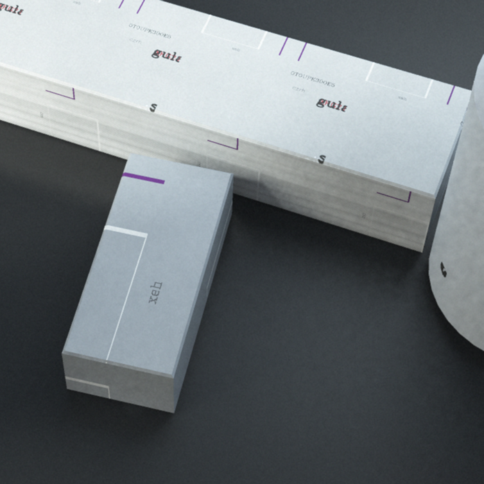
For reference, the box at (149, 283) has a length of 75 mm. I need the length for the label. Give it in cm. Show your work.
Actual size = 7.5 cm (your figure)
So the length is 7.5 cm.
